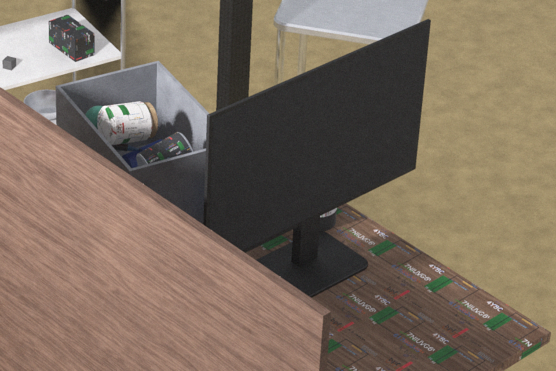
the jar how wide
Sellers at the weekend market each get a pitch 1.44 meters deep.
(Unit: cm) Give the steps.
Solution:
Distance from the camera ≈ 446.1 cm
Edges: (125, 103), (130, 142)
Span in the image = √((130 - 125)² + (142 - 103)²) = 39 px
Focal length ≈ 2020 px
Real span = distance from the camera × span in the image / focal length = 446.1 × 39 / 2020 = 8.6 cm
